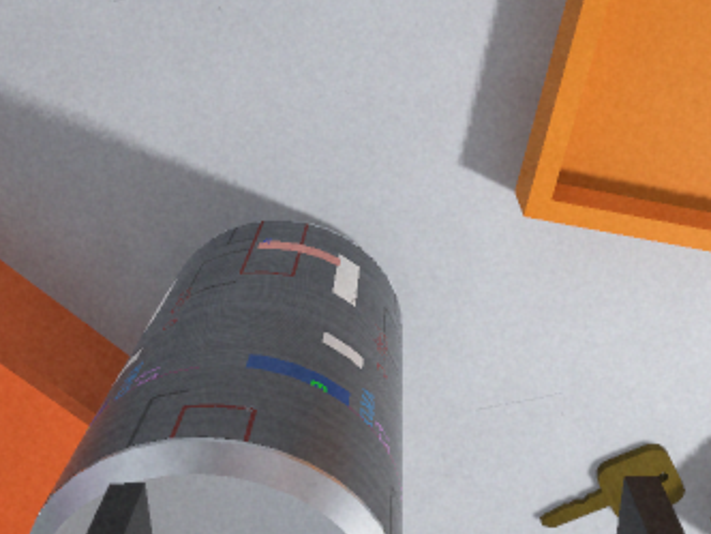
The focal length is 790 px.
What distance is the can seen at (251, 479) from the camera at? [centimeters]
14.5
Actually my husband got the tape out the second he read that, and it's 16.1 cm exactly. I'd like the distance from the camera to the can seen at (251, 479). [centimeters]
16.1
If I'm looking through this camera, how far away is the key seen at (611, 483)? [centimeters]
30.7
